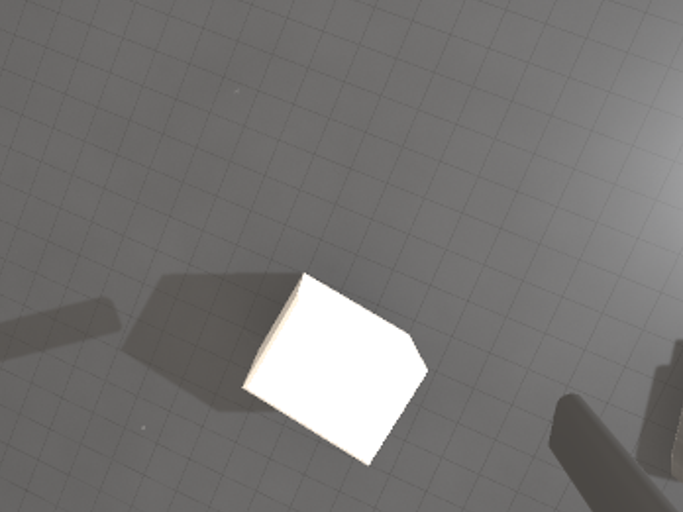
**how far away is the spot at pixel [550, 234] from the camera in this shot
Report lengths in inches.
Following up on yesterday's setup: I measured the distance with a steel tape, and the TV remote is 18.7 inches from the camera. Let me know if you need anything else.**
7.4 inches

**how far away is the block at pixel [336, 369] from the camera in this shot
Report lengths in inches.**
6.1 inches

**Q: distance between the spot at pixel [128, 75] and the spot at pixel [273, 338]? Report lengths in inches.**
4.2 inches

